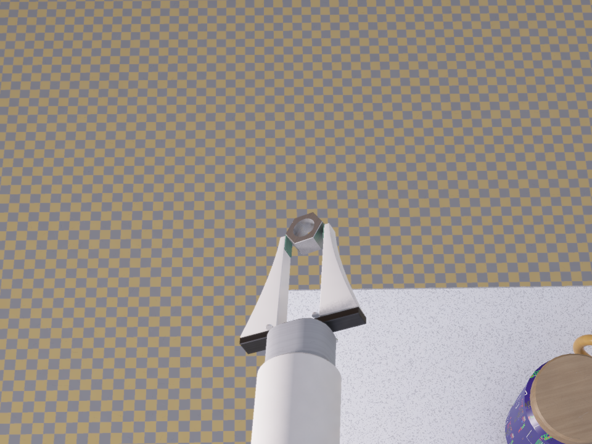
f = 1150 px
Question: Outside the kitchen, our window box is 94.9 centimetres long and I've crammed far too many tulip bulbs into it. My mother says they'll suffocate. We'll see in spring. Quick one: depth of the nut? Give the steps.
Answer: Actual size ≈ 2.7 cm
Opposite edges: (294, 246), (321, 221)
Apparent size = √((321 − 294)² + (246 − 221)²) = 37 px
Distance = focal length × actual size / apparent size = 1150 × 2.7 / 37 = 83.9 cm
